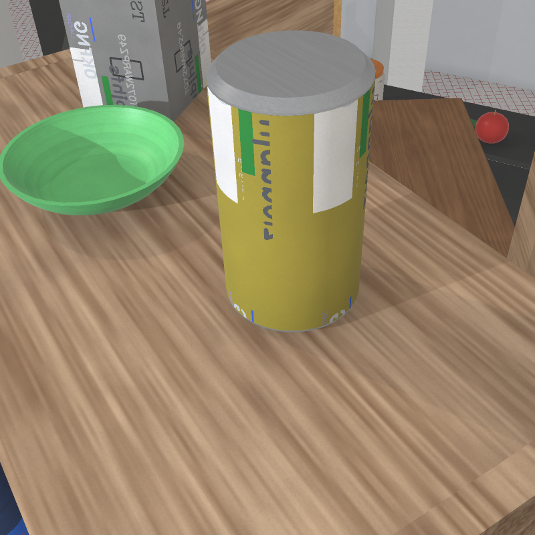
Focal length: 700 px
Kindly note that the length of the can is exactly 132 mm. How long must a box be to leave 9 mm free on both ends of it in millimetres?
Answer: That would be 150 mm.
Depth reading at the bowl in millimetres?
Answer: The distance from the camera to the bowl is 445 mm.
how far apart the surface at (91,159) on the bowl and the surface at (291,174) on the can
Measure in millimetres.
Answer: Going straight from the surface at (91,159) on the bowl to the surface at (291,174) on the can covers 216 mm.
